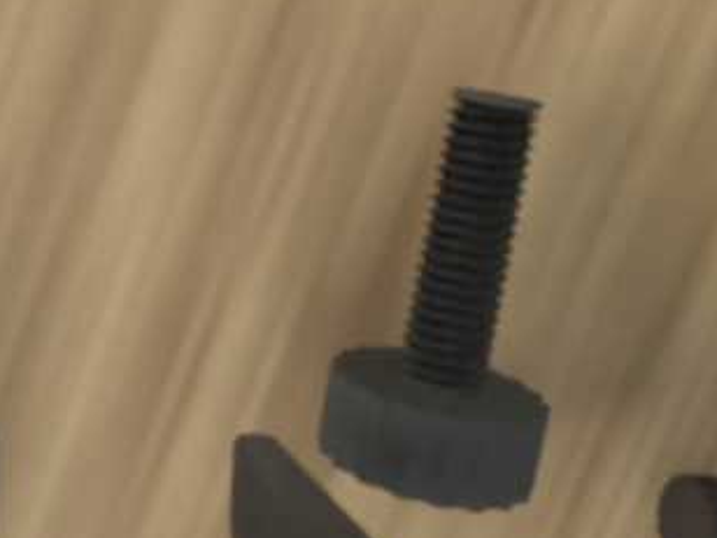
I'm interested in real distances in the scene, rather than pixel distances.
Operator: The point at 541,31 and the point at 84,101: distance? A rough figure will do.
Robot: 5 cm
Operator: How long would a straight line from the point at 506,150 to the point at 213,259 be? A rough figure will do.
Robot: 4 cm
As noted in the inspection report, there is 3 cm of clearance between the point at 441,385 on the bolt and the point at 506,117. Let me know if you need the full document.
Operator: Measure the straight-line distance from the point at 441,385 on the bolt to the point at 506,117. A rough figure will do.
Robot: 3 cm
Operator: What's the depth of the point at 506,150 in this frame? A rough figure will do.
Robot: 14 cm
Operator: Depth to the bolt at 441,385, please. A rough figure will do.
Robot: 14 cm
